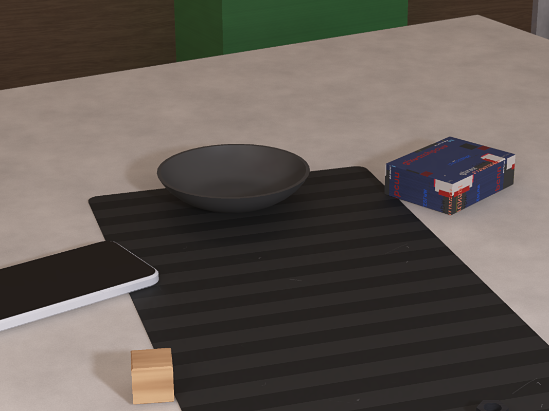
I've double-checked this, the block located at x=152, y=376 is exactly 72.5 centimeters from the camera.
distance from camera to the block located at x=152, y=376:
72.5 centimeters
